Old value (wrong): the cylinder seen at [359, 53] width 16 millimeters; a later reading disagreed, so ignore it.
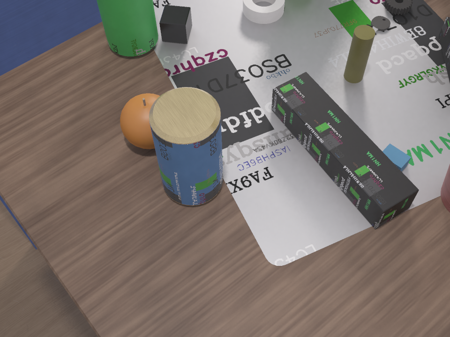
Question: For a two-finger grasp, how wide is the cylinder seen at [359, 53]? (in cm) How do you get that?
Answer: Depth ≈ 65.2 cm
Opposite edges: (349, 51), (368, 56)
Size in the image = √((368 − 349)² + (56 − 51)²) = 20 px
Focal length ≈ 570 px
Real size = depth × size in the image ÷ focal length = 65.2 × 20 ÷ 570 = 2.3 cm
